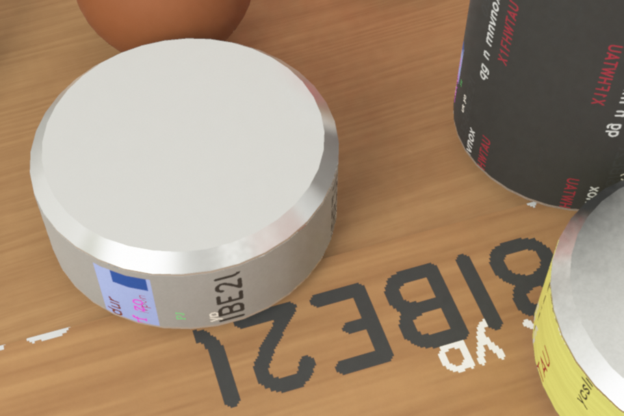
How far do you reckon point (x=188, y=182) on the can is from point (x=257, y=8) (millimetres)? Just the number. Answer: 115
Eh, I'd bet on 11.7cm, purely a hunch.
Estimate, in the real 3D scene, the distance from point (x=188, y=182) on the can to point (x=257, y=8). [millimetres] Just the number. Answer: 115
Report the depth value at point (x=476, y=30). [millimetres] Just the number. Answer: 291
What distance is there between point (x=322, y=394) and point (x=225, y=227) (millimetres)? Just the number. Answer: 52
